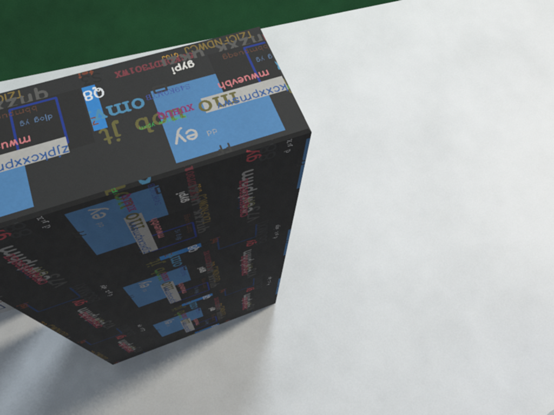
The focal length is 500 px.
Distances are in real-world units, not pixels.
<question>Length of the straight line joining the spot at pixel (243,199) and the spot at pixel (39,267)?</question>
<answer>Measured point to point, the spot at pixel (243,199) and the spot at pixel (39,267) are 5.5 centimetres apart.</answer>
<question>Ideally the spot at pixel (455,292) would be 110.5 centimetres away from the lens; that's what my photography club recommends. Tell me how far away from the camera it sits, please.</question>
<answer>The camera is separated from the spot at pixel (455,292) by 27.7 centimetres.</answer>
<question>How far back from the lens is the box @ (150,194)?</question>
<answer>The depth of the box @ (150,194) is 11.7 centimetres.</answer>
